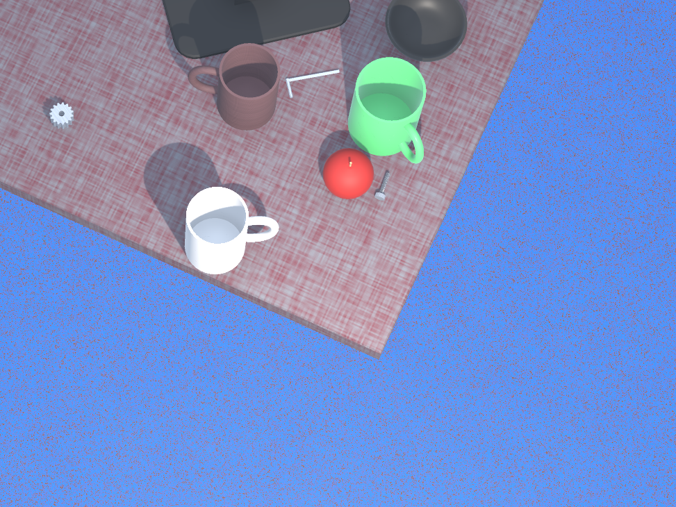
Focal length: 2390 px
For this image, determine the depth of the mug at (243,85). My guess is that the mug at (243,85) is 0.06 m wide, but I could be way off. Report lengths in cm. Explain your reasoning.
Physical size ≈ 8.3 cm
Opposite edges: (217, 102), (279, 70)
Apparent size = √((279 − 217)² + (102 − 70)²) = 70 px
Depth = focal length × physical size / apparent size = 2390 × 8.3 / 70 = 283.4 cm
